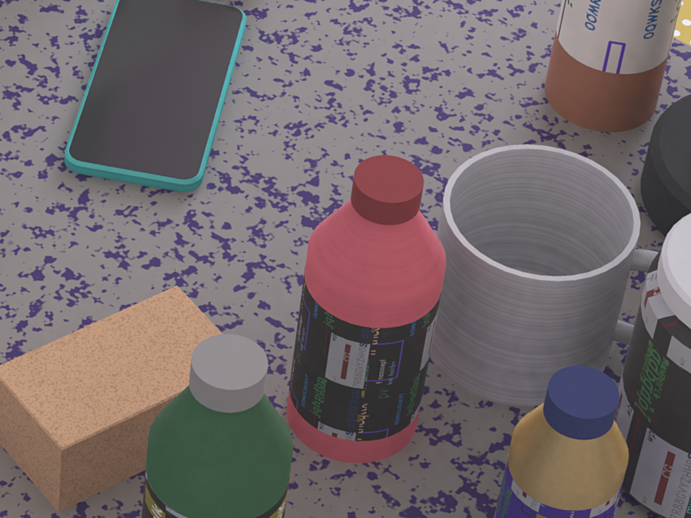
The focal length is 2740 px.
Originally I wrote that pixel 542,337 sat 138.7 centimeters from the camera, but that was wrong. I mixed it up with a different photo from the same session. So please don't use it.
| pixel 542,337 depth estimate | 124.7 centimeters |
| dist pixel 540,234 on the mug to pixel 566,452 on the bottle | 21 centimeters |
